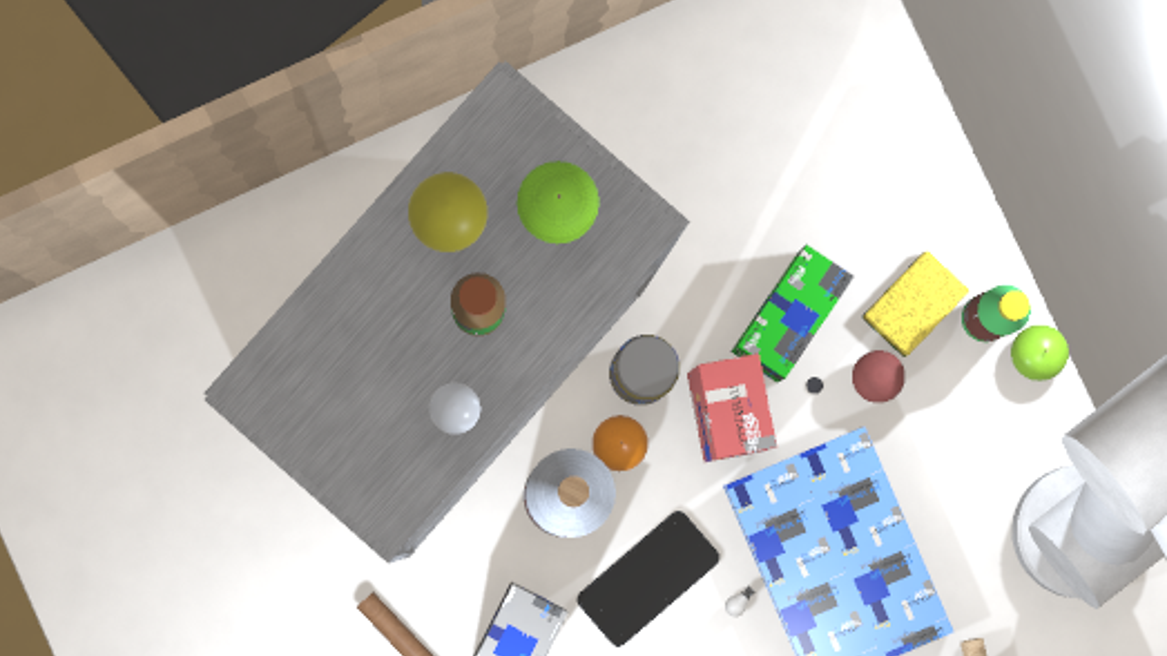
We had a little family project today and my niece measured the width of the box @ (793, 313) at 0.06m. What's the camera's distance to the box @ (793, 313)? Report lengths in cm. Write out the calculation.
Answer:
Real size = 6.0 cm (as stated)
Edge pixels: (767, 297), (815, 329)
Size in the image = sqrt((815 - 767)^2 + (329 - 297)^2) = 58 px
Focal length: about 2510 px
Depth = focal length * real size / size in the image = 2510 * 6.0 / 58 = 259.7 cm
